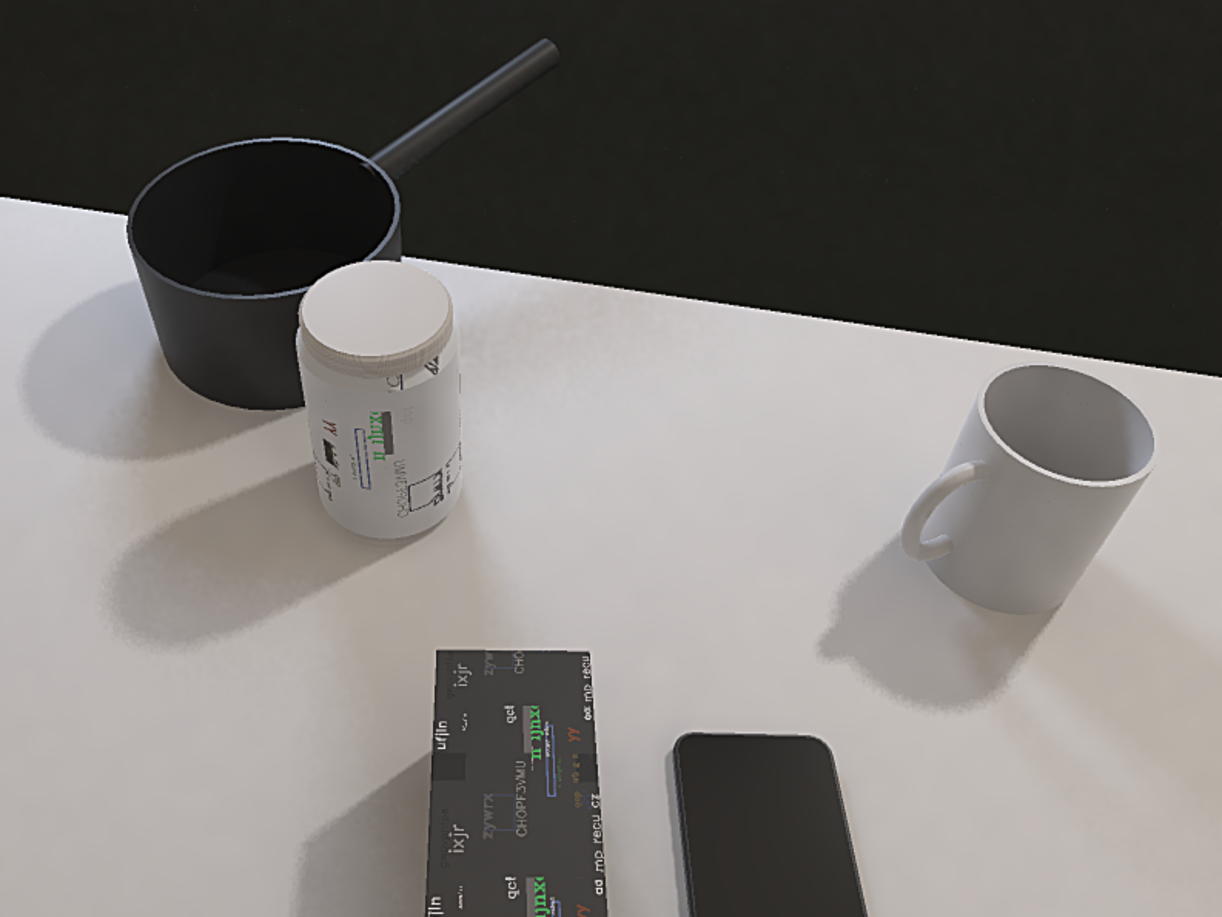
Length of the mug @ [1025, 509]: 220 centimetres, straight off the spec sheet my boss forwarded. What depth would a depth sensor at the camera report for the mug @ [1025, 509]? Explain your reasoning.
220 centimetres can't be right, so I'll go by the picture.
Real span ≈ 13.4 cm
Endpoints: (956, 592), (1099, 378)
Span in the image = √((1099 - 956)² + (592 - 378)²) = 257 px
Focal length ≈ 1090 px
Depth = focal length × real span / span in the image = 1090 × 13.4 / 257 = 56.8 cm
